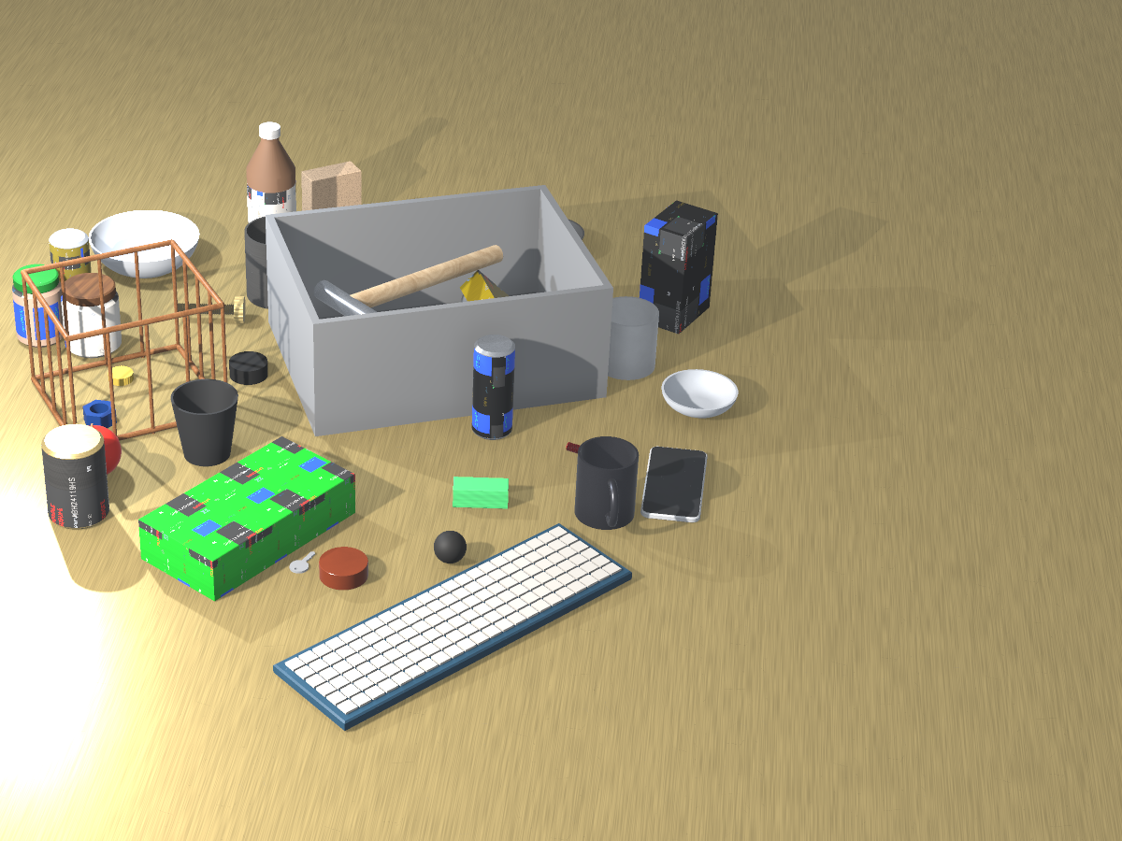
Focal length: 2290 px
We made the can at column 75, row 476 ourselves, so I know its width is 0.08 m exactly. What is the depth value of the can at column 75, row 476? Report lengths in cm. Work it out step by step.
Physical span ≈ 8.0 cm (as stated)
Opposite edges: (44, 479), (106, 474)
Apparent span = sqrt((106 - 44)^2 + (479 - 474)^2) = 62 px
Distance from the camera = focal length * physical span / apparent span = 2290 * 8.0 / 62 = 295.5 cm
